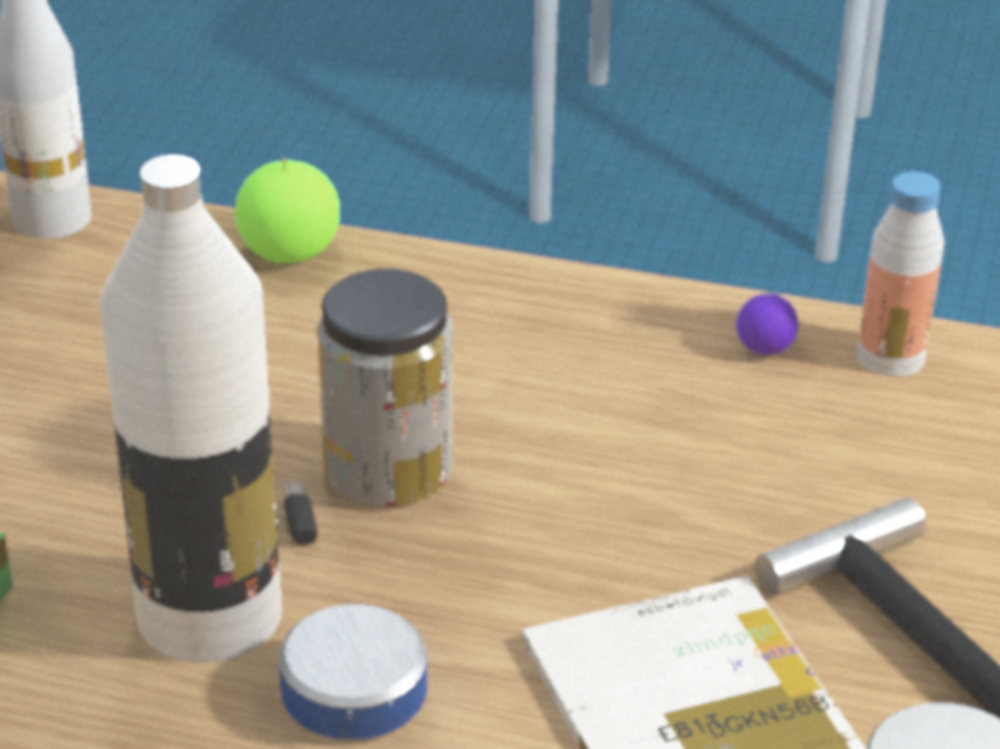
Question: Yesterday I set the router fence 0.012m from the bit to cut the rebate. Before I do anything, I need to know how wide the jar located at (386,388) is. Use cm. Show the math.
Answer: Depth ≈ 140.7 cm
Endpoints: (321, 387), (451, 387)
Apparent size = 451 - 321 = 130 px
Focal length ≈ 2270 px
Real size = depth * apparent size / focal length = 140.7 * 130 / 2270 = 8.1 cm
